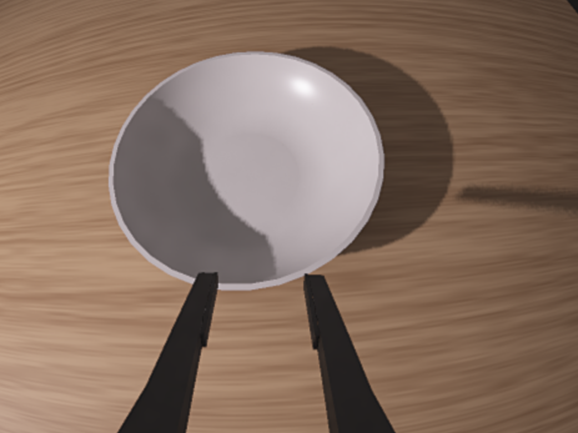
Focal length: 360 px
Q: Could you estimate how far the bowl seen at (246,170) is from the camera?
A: Around 23.7 centimeters
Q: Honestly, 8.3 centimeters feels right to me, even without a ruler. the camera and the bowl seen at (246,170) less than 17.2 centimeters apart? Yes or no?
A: No
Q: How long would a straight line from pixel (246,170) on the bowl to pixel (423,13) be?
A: Around 25.4 centimeters
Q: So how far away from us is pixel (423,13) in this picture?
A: Around 31.4 centimeters
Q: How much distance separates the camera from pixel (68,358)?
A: Around 19.1 centimeters
